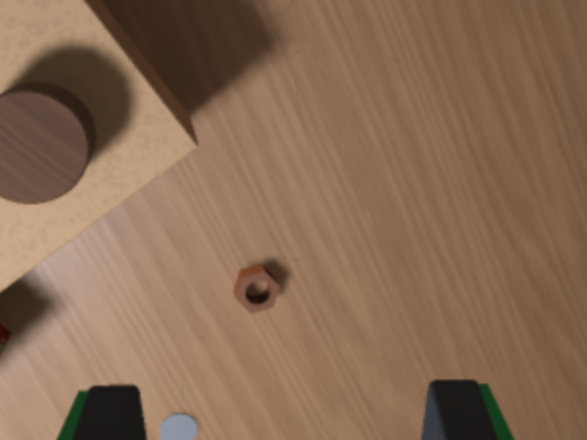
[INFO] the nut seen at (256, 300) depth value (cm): 42.3
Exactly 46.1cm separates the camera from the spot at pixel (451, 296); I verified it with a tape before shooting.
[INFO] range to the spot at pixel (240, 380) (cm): 44.7
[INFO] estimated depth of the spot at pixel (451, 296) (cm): 46.1
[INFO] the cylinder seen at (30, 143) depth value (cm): 25.8
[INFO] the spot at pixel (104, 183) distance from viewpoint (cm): 29.8
